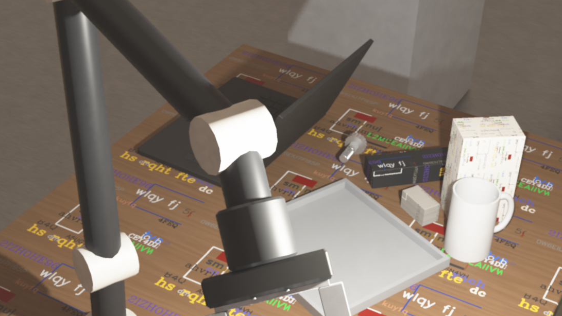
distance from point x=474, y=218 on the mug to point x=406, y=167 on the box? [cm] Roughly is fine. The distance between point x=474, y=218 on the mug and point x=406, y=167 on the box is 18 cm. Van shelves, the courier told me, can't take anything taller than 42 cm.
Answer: 18
